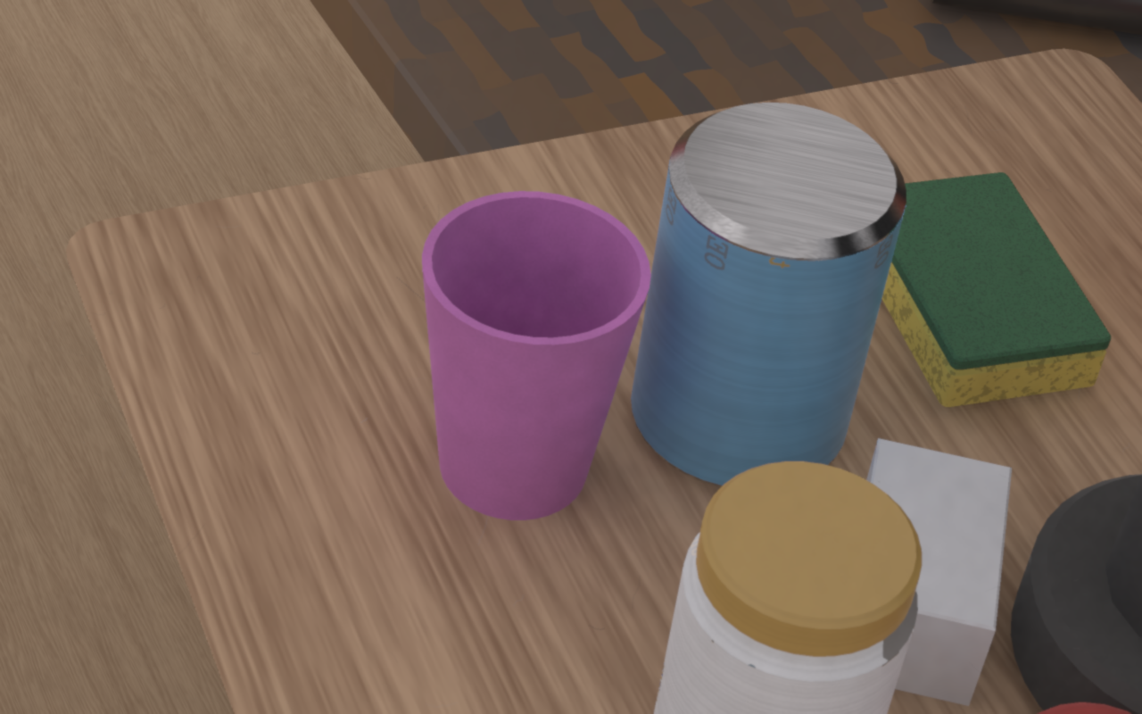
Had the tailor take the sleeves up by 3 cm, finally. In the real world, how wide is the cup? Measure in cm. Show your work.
Distance from the camera ≈ 69.6 cm
Endpoints: (431, 363), (629, 346)
Apparent size = √((629 - 431)² + (363 - 346)²) = 199 px
Focal length ≈ 2290 px
True size = distance from the camera · apparent size / focal length = 69.6 · 199 / 2290 = 6.0 cm
